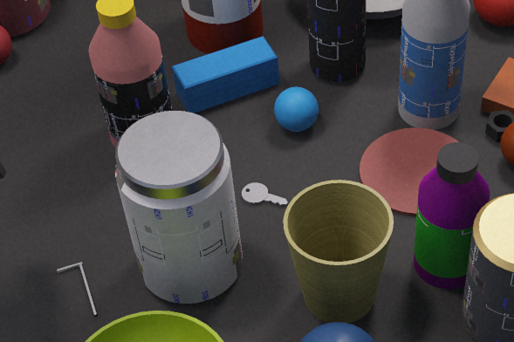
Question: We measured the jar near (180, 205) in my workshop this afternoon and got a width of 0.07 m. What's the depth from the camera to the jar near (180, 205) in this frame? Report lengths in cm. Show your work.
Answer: Physical span = 7.0 cm (as stated)
Opposite edges: (125, 218), (234, 196)
Span in the image = √((234 − 125)² + (218 − 196)²) = 111 px
Focal length ≈ 1080 px
Depth = focal length × physical span / span in the image = 1080 × 7.0 / 111 = 68.1 cm
